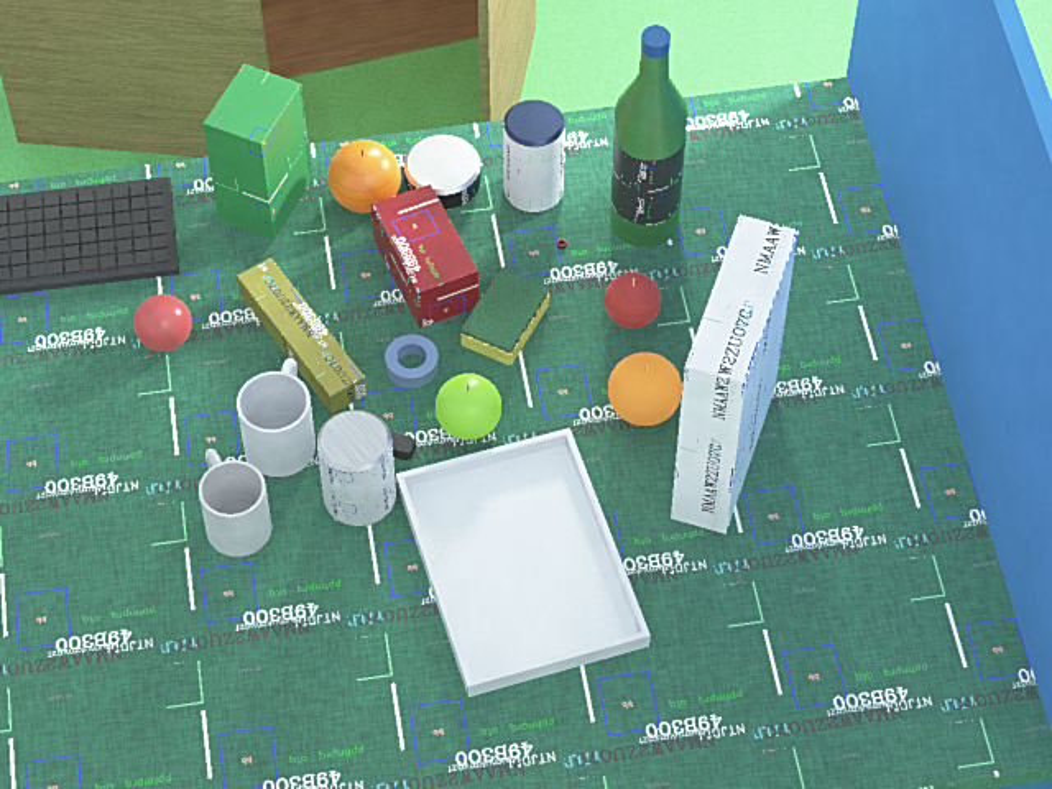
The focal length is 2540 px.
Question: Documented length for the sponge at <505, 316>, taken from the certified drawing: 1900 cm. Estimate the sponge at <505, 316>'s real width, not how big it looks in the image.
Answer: roughly 6 cm

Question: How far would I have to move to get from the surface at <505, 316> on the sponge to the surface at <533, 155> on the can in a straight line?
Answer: roughly 18 cm

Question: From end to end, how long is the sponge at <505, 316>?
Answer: 1900 cm can't be right. It looks like about 10 cm.

